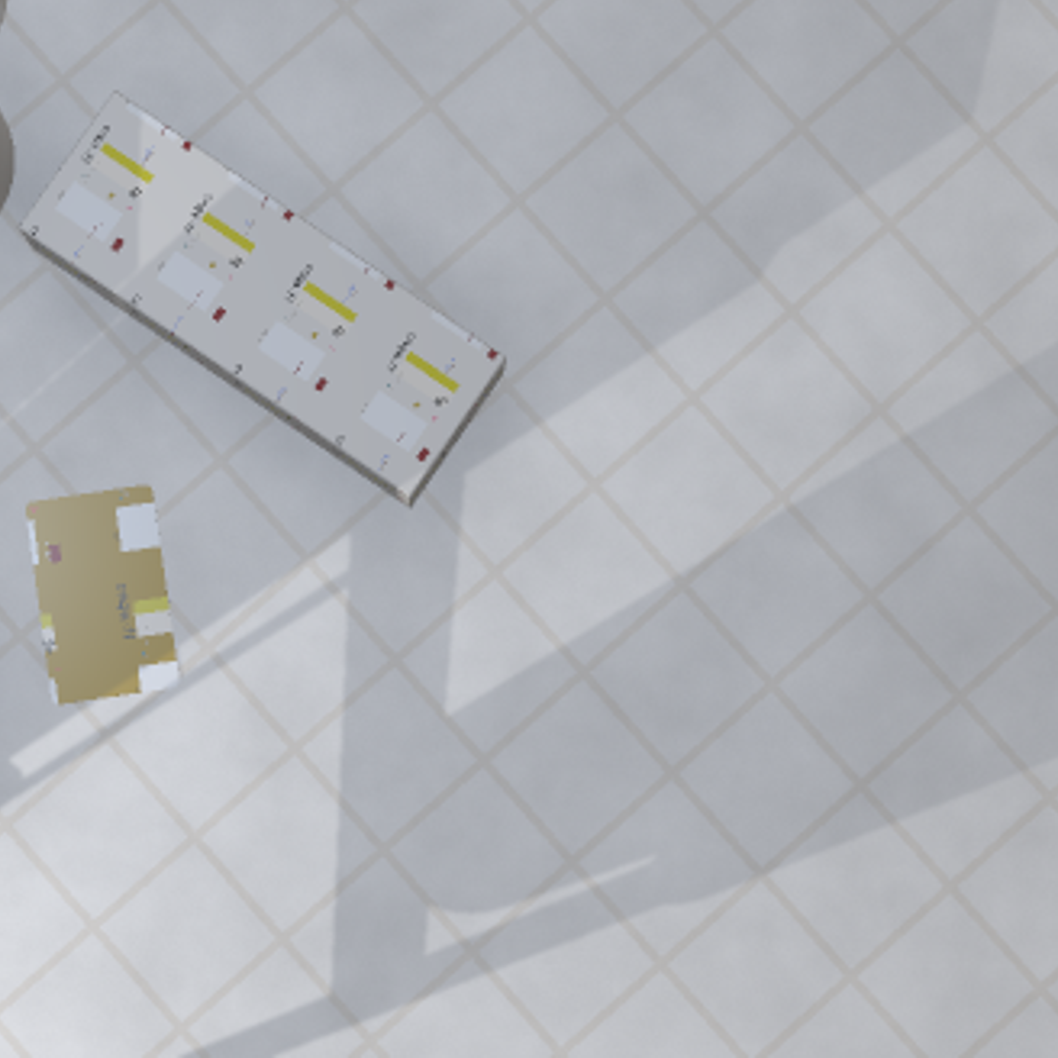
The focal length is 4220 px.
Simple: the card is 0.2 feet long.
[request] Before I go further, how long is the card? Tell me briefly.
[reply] Based on your figure, 0.2 feet.
